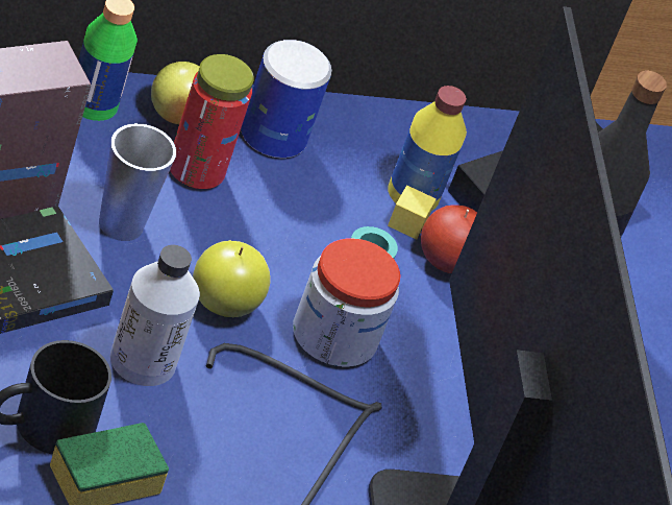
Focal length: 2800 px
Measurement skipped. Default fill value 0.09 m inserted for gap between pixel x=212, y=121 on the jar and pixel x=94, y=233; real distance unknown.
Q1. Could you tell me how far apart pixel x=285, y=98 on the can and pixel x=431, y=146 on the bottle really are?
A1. About 0.16 m.

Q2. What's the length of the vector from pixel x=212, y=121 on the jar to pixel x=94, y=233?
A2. About 0.16 m.

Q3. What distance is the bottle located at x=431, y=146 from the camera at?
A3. About 2.92 m.

